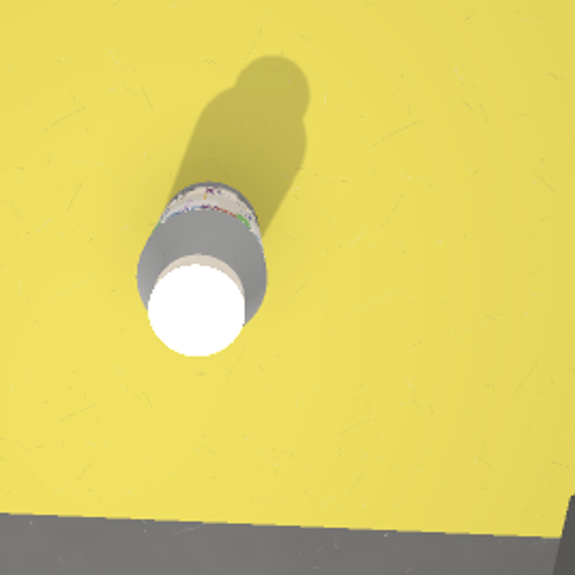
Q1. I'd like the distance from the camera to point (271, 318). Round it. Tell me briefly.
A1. The range from the camera to point (271, 318) is 32 cm.

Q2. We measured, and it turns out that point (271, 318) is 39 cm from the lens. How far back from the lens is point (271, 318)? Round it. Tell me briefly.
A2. Seen from the camera, point (271, 318) lies at a depth of 39 cm.

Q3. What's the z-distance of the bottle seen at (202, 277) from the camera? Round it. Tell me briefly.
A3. The distance between the lens and the bottle seen at (202, 277) is 24 cm.

